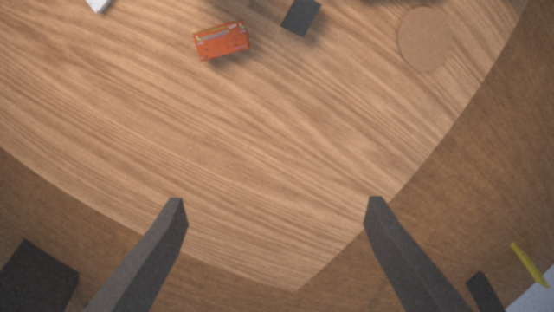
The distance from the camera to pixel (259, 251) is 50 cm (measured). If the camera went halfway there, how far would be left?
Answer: 25 cm
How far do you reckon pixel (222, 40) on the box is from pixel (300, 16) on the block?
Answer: ~9.7 cm
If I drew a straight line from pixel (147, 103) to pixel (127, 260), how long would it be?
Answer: ~33.1 cm
